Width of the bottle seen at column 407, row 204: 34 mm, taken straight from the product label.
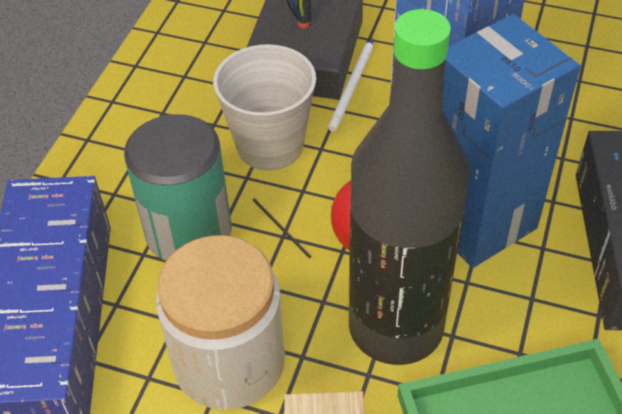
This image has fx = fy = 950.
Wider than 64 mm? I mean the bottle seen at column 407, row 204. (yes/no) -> no
